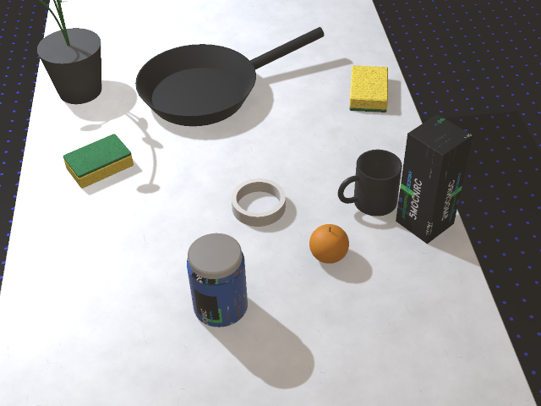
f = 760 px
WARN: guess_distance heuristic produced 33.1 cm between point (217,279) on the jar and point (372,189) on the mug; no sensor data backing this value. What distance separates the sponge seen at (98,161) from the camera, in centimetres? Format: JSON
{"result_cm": 136.1}
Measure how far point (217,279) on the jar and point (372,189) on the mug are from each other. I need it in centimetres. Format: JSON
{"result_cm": 33.5}
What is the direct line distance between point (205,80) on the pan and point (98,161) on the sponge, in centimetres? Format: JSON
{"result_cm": 32.7}
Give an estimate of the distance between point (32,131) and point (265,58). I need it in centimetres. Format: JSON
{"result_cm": 48.3}
